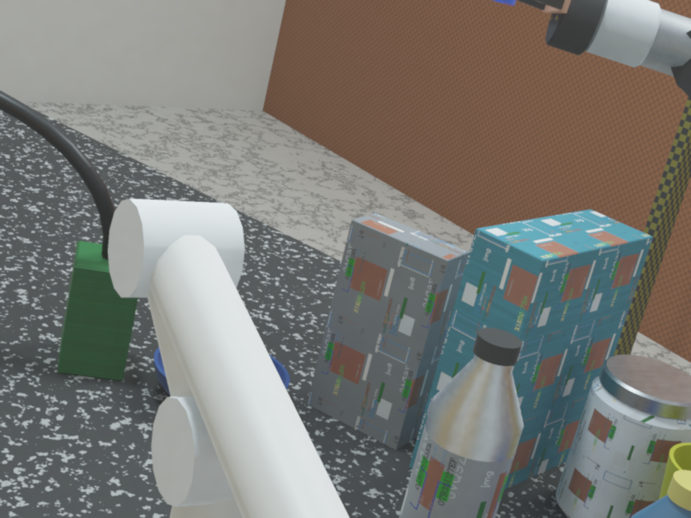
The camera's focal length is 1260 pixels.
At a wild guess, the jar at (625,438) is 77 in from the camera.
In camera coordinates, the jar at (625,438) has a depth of 38 in.
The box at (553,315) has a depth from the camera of 38 in.
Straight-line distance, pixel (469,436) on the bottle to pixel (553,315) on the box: 7 in.
